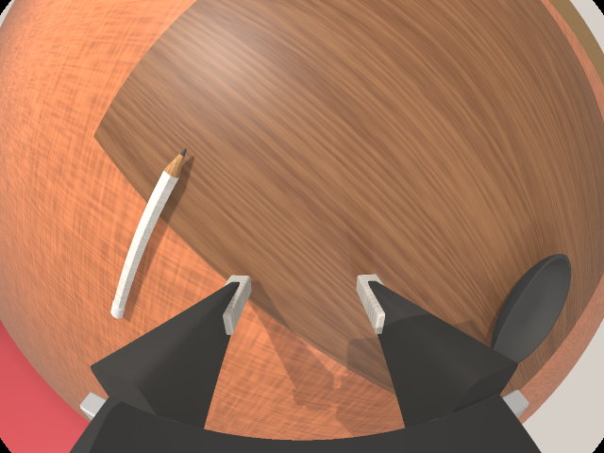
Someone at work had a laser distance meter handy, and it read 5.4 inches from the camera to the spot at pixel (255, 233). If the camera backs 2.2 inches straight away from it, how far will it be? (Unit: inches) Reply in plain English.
That would be 7.6 inches.

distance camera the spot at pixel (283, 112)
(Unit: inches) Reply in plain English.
The depth is 4.7 inches.

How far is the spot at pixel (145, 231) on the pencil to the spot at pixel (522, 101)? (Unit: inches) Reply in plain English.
I get 12.2 inches.

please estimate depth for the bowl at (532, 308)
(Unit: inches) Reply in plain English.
5.7 inches from the camera.

